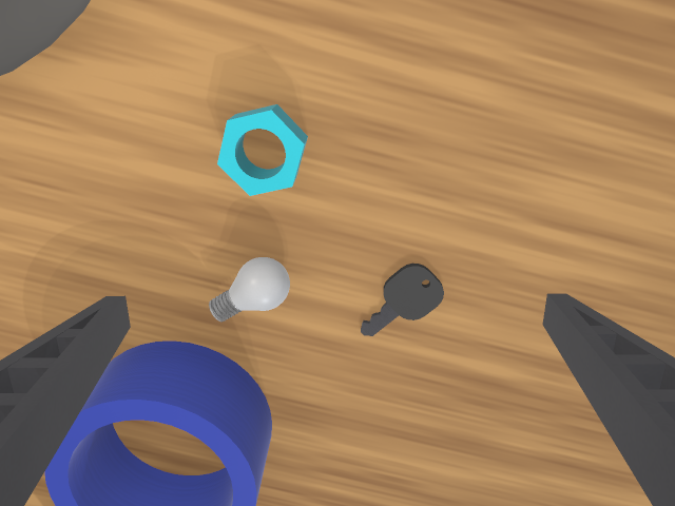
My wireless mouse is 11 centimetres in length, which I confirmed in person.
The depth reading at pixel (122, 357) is 28.6 centimetres.
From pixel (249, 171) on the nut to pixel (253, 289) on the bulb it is 5.1 centimetres.
